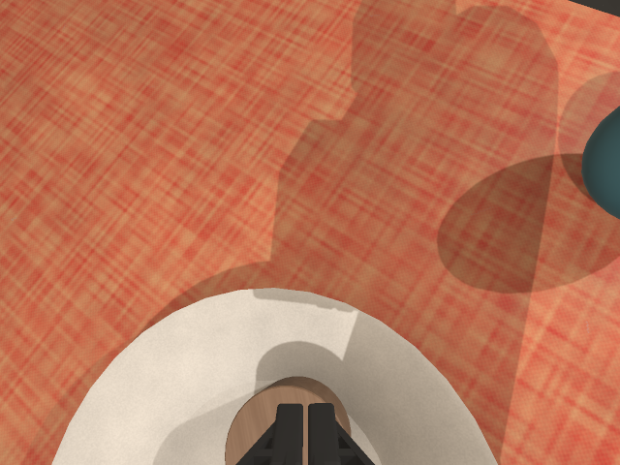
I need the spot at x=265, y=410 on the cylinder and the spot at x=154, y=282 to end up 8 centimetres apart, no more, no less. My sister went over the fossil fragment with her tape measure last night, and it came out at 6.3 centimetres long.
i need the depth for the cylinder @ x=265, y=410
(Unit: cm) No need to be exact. It's about 12 centimetres away.
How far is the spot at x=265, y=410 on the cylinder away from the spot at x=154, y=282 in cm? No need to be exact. Just about 9 centimetres.
